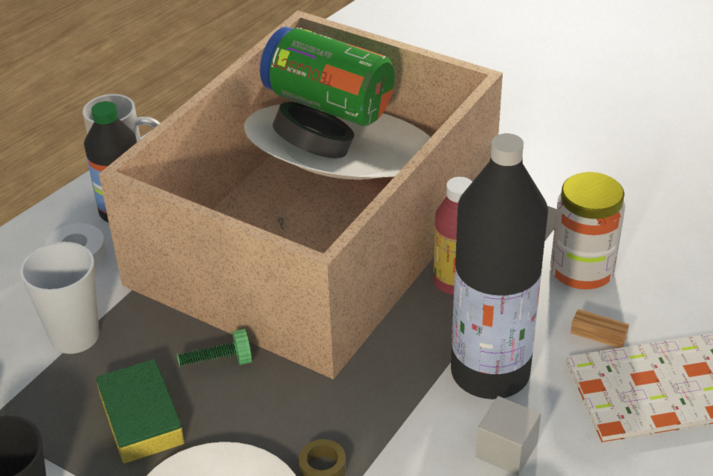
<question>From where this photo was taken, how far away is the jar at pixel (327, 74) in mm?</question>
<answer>1437</answer>
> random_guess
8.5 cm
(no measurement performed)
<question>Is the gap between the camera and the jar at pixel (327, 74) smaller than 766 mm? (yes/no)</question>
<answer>no</answer>
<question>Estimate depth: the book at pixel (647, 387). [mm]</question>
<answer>1294</answer>
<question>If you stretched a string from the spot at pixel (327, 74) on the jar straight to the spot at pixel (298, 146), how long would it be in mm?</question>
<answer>92</answer>
